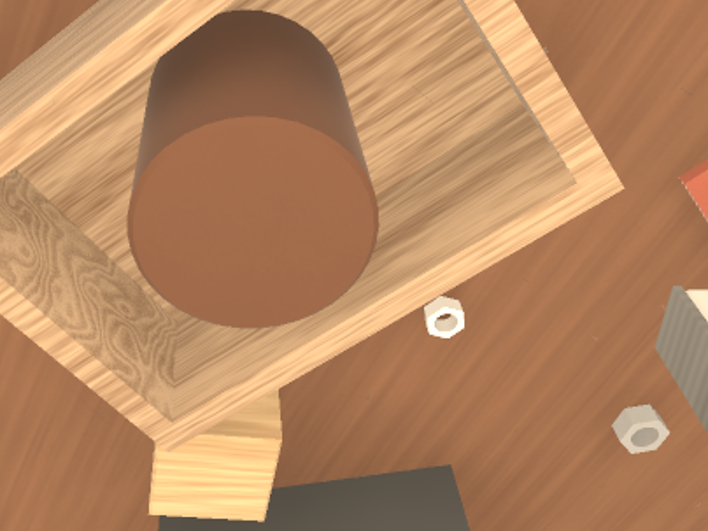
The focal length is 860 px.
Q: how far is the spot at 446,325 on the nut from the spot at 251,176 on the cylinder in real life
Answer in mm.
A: 109
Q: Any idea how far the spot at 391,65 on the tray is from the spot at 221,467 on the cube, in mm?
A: 107
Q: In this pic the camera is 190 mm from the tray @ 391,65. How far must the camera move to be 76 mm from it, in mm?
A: 114
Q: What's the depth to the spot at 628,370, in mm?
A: 258
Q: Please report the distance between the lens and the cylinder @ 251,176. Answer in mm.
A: 140
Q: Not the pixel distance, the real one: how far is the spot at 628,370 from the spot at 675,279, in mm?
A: 33
